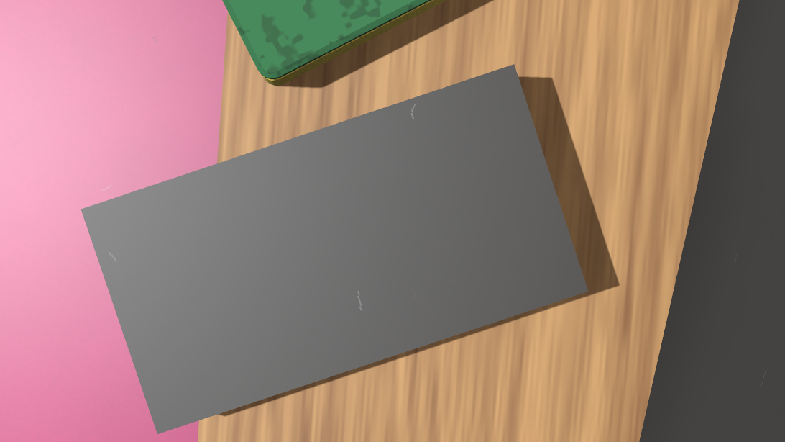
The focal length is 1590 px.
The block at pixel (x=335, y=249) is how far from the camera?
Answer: 27.9 centimeters.
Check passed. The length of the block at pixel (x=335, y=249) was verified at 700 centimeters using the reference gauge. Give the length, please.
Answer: I think there's been a mix-up: it looks like 8 centimeters, not 700 centimeters.
